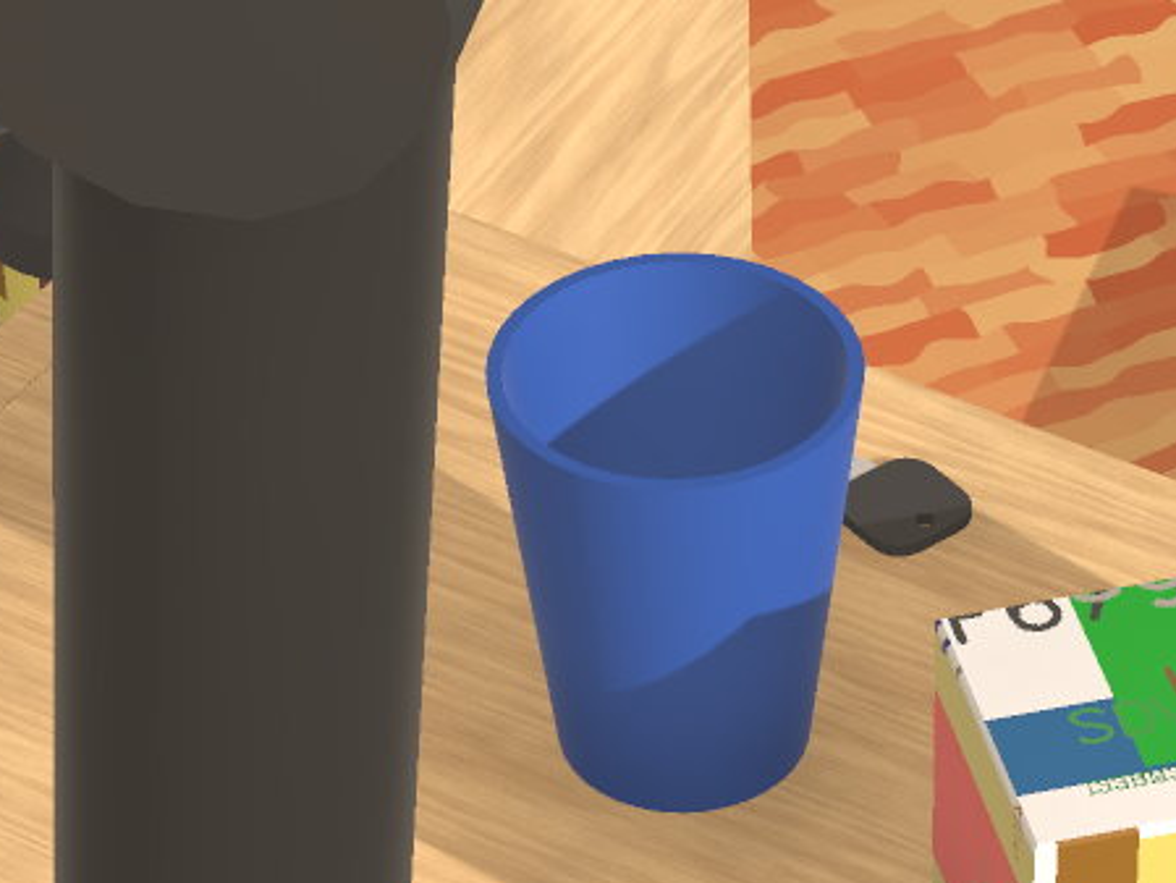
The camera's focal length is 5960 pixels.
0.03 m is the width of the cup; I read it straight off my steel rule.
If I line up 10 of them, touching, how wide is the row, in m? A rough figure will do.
0.3 m.
